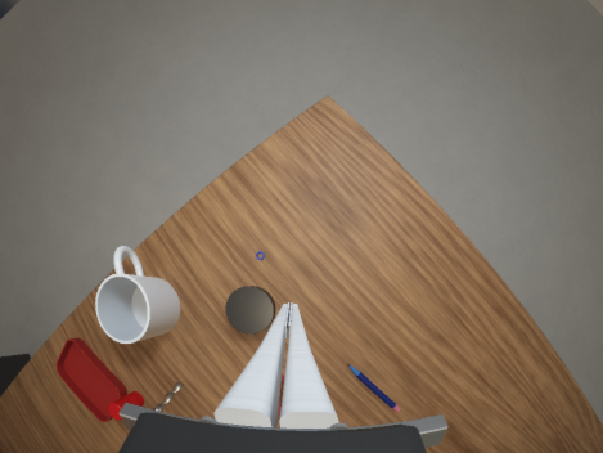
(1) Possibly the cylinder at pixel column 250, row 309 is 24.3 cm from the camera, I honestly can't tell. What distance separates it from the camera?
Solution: 31.6 cm
